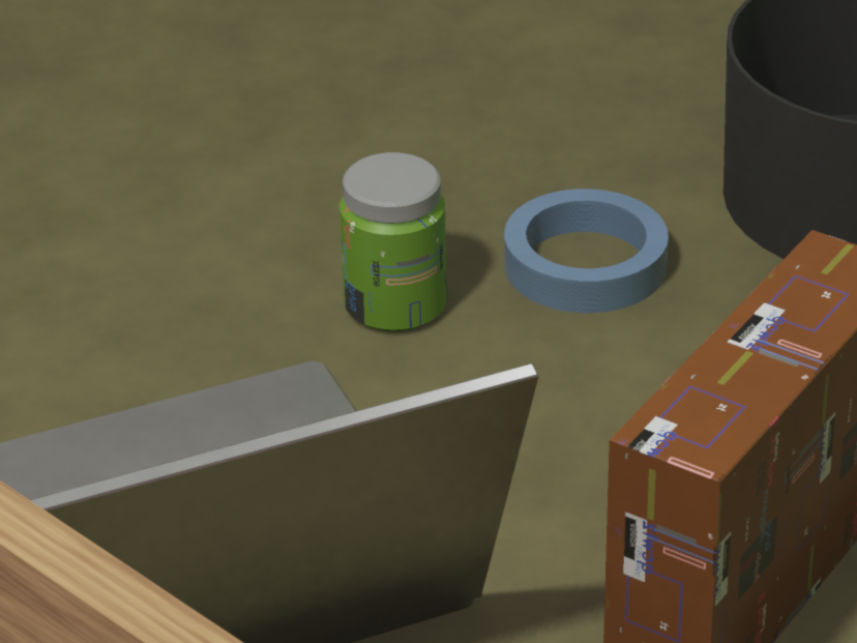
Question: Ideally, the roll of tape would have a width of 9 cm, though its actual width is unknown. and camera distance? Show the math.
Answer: Real span ≈ 10.1 cm
Edge pixels: (504, 251), (667, 251)
Span in pixels = 667 − 504 = 163 px
Focal length ≈ 2910 px
Depth = focal length × real span / span in pixels = 2910 × 10.1 / 163 = 180.3 cm
